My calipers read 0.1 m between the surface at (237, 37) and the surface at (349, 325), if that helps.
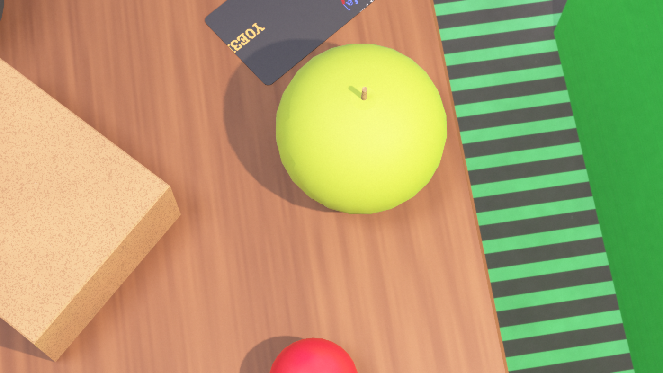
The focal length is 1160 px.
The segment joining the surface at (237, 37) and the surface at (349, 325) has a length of 0.1 m.
